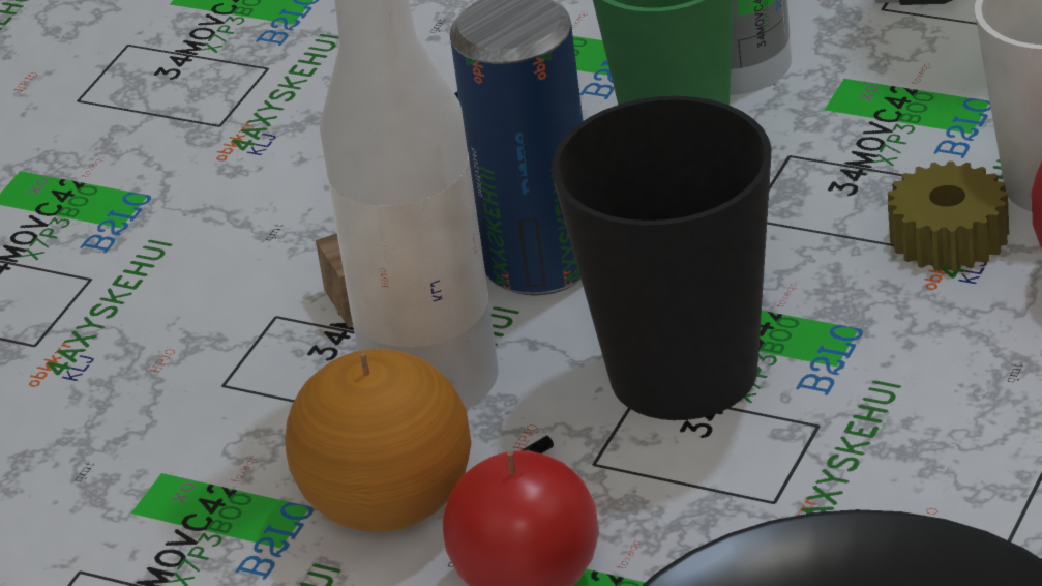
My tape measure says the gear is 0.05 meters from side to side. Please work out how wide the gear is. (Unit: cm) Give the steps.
True size: about 5.0 cm (given)
So the width is 5.0 cm.
